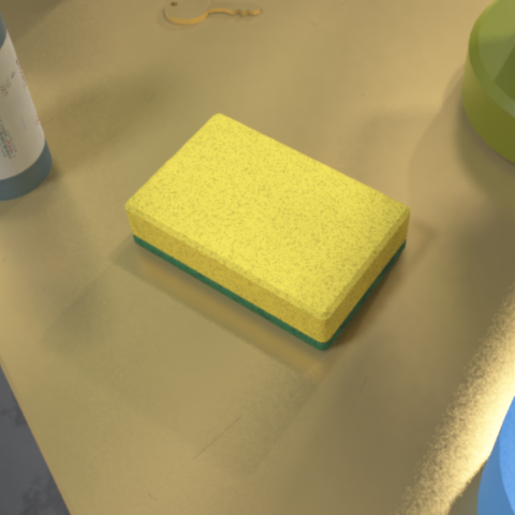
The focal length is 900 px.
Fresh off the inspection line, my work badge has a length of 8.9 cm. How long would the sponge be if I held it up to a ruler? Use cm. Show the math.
Depth ≈ 39.2 cm
Opposite edges: (166, 163), (376, 285)
Size in the image = √((376 − 166)² + (285 − 163)²) = 243 px
Real size = depth × size in the image / focal length = 39.2 × 243 / 900 = 10.6 cm
